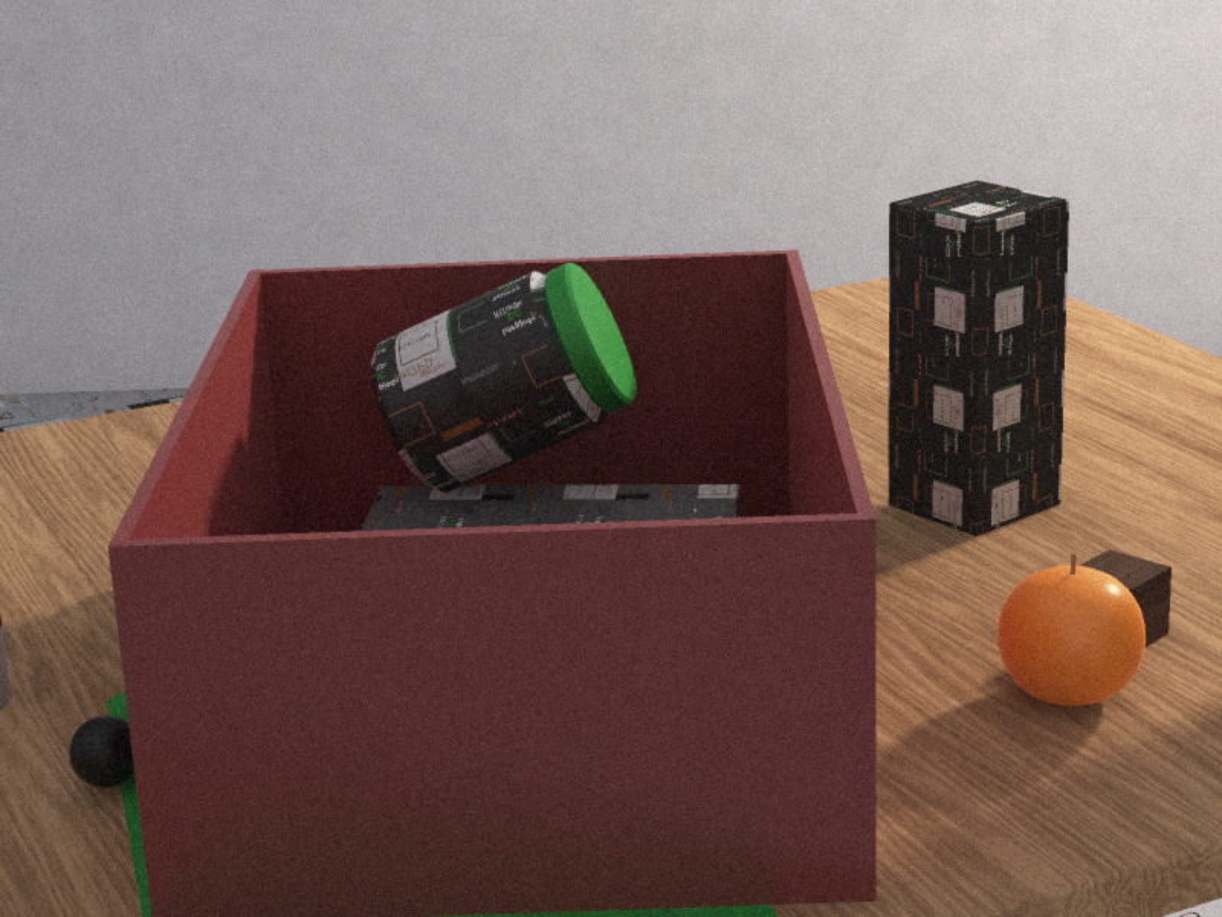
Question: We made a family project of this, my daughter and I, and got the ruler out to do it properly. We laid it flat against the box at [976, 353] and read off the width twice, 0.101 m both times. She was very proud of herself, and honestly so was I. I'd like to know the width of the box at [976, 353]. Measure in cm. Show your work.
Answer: True size = 10.1 cm (your figure)
There's nothing to calculate: the width is 10.1 cm.
